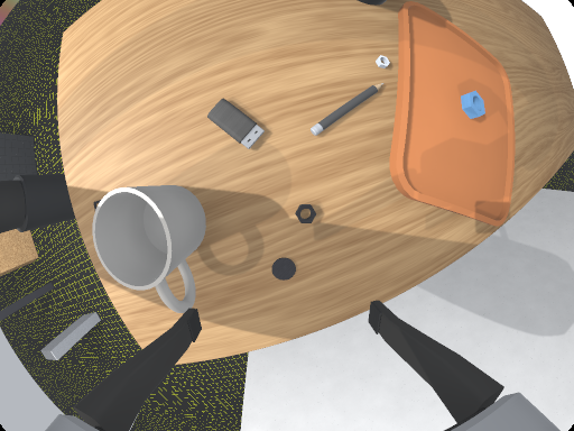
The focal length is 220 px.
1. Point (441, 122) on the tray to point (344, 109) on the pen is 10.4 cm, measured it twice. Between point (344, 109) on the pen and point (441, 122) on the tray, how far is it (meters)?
0.104 m
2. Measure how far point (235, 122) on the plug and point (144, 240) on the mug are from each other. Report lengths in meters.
0.117 m
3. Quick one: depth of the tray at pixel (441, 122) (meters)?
0.162 m
